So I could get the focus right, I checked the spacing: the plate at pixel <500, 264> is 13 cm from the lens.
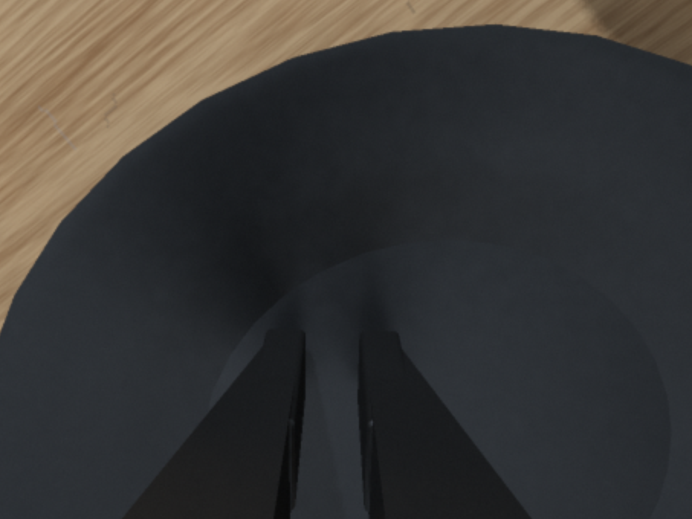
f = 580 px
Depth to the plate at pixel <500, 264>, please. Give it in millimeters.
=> 130 mm.
